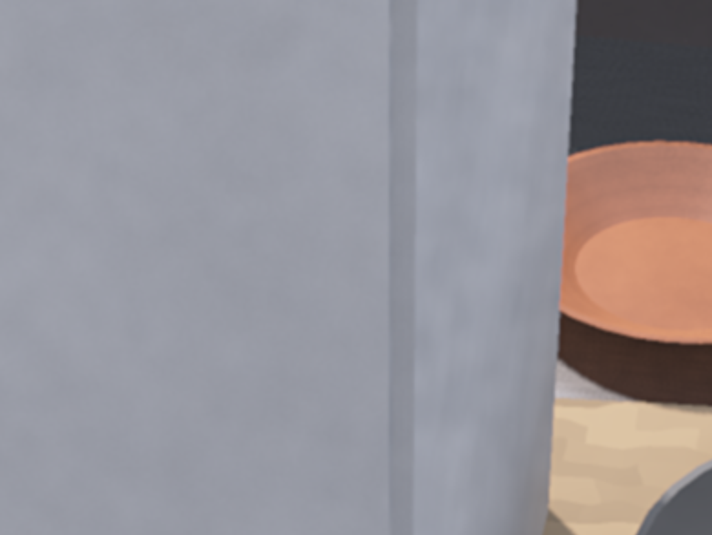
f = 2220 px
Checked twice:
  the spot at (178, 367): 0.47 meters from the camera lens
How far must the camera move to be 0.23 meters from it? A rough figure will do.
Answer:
That comes to 0.24 meters.
